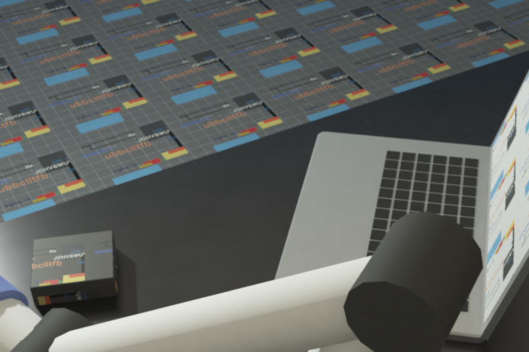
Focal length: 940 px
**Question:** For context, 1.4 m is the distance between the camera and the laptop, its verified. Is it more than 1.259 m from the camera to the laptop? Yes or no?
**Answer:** yes

